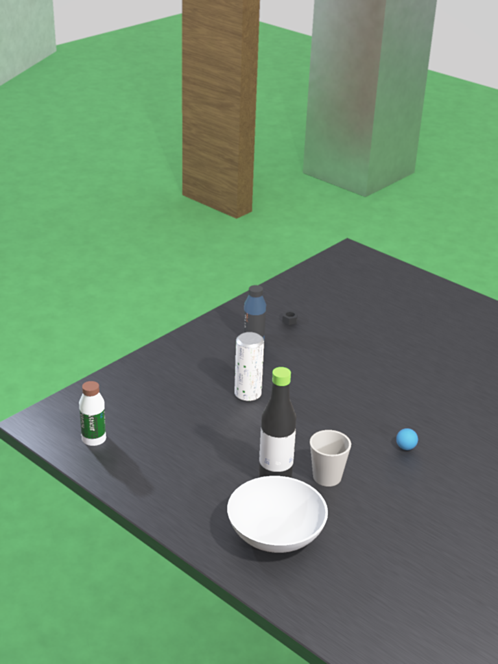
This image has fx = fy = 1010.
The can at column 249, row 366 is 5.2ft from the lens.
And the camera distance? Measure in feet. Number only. 5.2
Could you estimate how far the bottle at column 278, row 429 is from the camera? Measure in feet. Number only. 4.6
